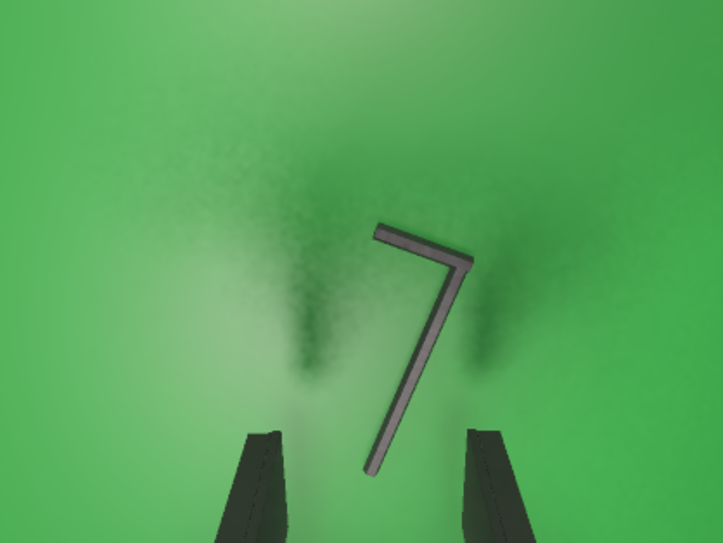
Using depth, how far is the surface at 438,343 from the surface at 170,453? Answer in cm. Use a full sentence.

A string stretched from the surface at 438,343 to the surface at 170,453 would measure 6 centimeters.

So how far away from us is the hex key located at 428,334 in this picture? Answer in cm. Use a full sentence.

The depth at the hex key located at 428,334 is 13 centimeters.

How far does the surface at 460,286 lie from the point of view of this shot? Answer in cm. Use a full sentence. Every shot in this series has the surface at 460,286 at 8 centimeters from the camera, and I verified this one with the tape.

The range from the camera to the surface at 460,286 is 8 centimeters.

